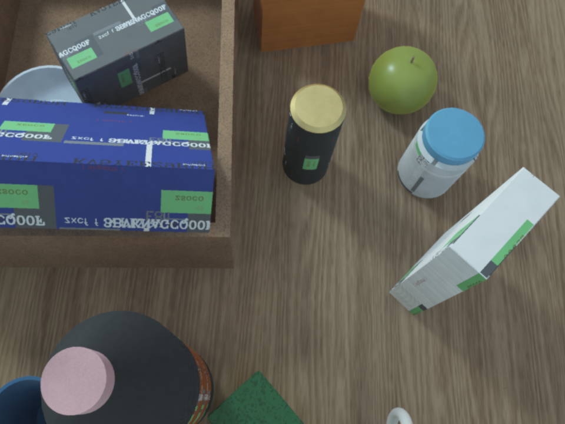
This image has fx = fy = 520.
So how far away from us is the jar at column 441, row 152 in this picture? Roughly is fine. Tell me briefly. In camera coordinates, the jar at column 441, row 152 has a depth of 52cm.
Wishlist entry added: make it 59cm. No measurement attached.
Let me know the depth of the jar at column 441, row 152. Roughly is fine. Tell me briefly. Measured from the camera, the jar at column 441, row 152 is 52cm away.
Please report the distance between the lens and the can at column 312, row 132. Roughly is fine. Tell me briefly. The distance between the lens and the can at column 312, row 132 is 49cm.
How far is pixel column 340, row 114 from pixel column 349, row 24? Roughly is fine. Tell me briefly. Taking depth into account, pixel column 340, row 114 and pixel column 349, row 24 are 21cm apart.
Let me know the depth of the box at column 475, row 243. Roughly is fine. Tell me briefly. The z-distance from the camera to the box at column 475, row 243 is 40cm.
